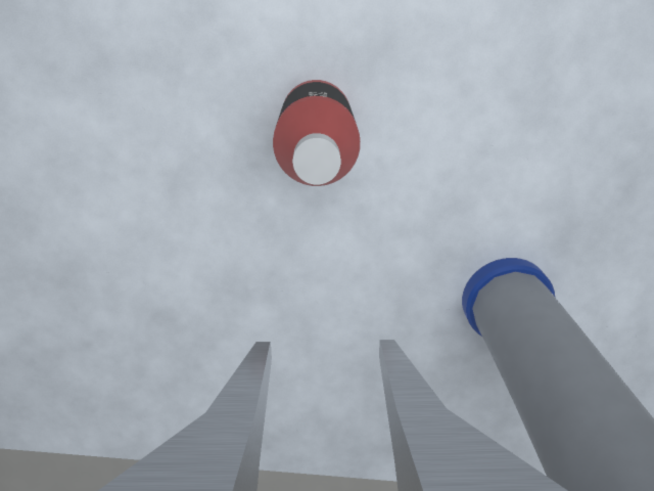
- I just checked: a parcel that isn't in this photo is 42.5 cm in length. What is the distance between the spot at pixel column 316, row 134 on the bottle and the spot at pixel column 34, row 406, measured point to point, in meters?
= 0.487
